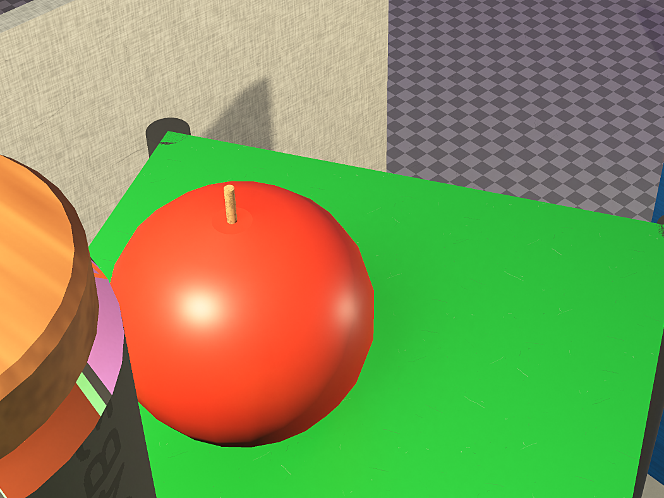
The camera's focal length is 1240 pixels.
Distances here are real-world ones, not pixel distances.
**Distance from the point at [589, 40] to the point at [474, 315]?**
2.855 meters or so.

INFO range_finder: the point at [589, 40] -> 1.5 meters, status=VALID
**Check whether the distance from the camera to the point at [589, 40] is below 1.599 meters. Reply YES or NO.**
YES.

